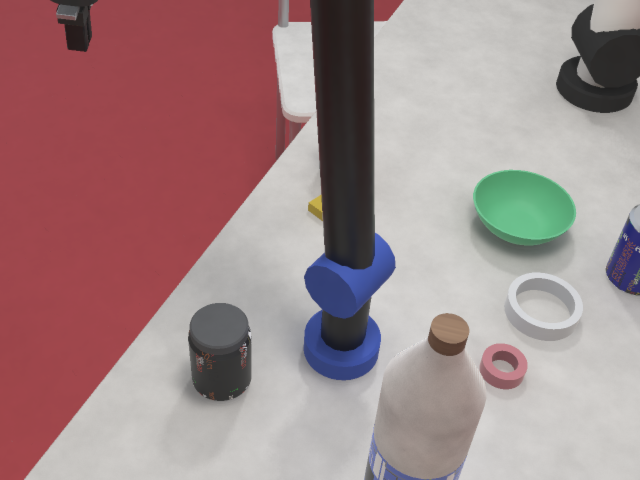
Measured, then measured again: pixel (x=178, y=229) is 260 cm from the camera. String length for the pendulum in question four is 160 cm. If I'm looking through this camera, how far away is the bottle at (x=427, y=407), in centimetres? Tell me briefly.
That's 74.8 cm.
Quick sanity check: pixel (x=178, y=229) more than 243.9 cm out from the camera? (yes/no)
Yes.
